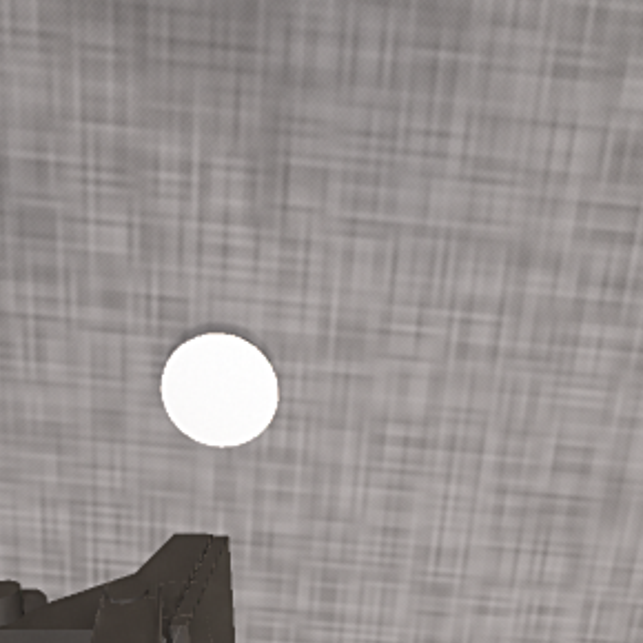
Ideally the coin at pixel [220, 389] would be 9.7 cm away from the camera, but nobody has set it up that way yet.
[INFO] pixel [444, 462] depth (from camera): 16.2 cm.
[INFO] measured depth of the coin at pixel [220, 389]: 16 cm.
